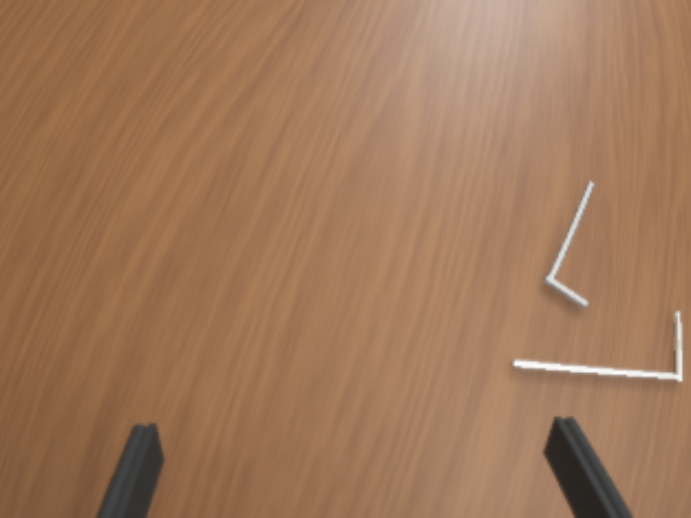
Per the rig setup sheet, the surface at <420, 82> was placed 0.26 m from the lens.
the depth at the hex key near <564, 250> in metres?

0.23 meters from the camera.

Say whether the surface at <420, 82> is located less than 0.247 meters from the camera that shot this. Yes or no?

no

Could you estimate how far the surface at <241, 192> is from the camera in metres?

0.231 meters from the camera.

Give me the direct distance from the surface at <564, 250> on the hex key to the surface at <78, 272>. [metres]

0.223 meters

